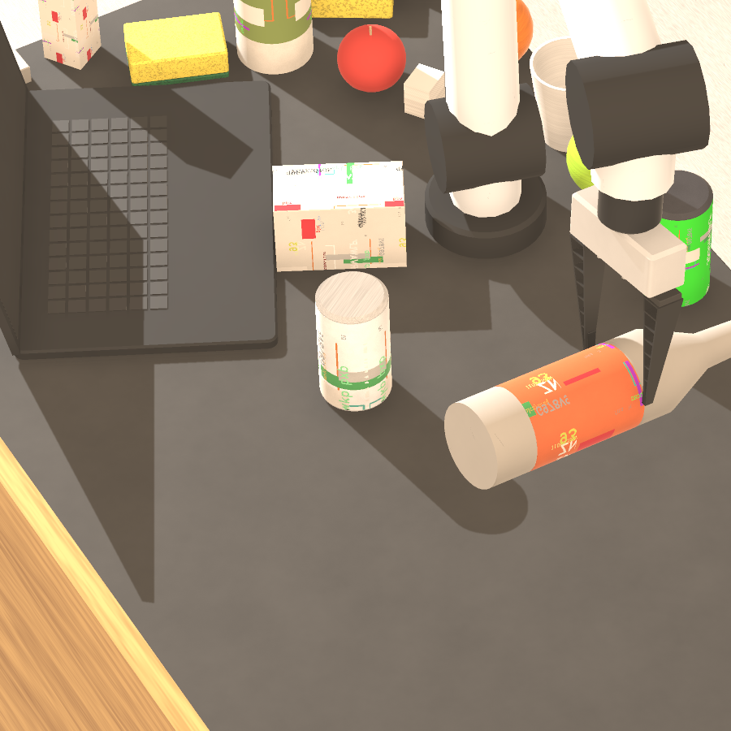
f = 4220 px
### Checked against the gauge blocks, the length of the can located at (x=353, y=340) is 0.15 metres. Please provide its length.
0.15 metres

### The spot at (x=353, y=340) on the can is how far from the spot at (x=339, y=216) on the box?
~0.22 metres

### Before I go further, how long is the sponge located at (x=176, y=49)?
~0.11 metres

